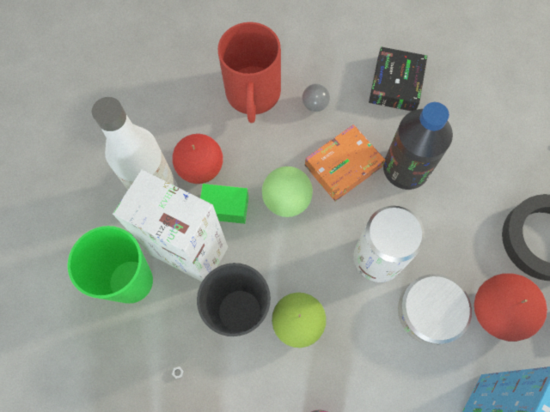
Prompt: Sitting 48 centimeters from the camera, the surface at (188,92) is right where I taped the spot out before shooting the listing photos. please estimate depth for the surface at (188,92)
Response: 48 centimeters

